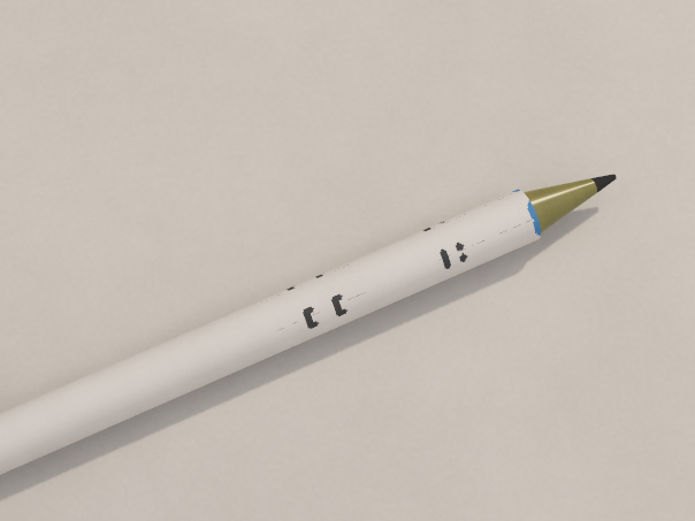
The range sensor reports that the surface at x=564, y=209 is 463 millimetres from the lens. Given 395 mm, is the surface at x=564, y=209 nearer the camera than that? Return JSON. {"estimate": false}
